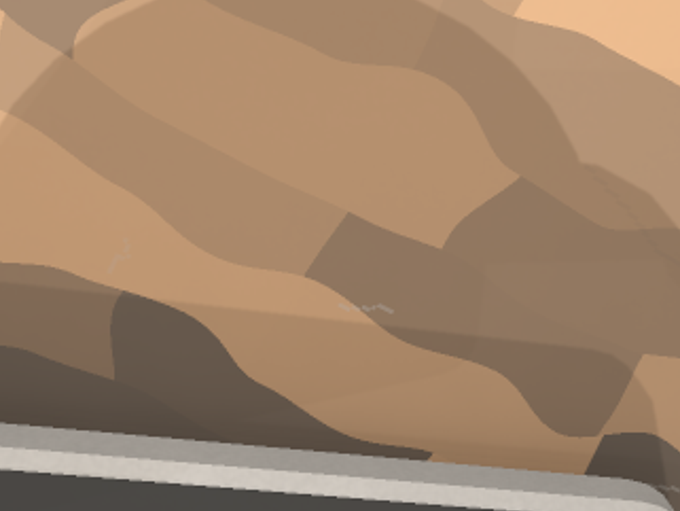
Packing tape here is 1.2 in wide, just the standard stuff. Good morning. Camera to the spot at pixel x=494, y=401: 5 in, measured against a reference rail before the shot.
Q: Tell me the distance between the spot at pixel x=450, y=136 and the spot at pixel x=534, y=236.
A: Roughly 0.6 in
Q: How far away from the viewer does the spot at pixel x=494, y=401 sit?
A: 5 in
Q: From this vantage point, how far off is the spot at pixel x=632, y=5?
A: Roughly 4.3 in
